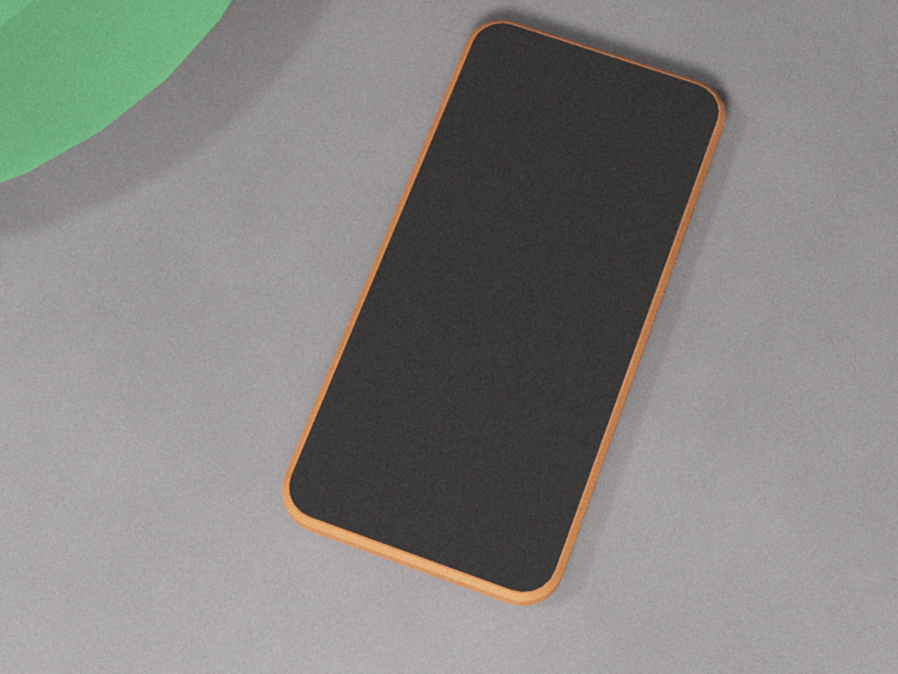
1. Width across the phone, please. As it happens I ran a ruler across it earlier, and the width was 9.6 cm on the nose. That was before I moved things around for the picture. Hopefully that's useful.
9.6 cm
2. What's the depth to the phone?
approximately 65.1 cm
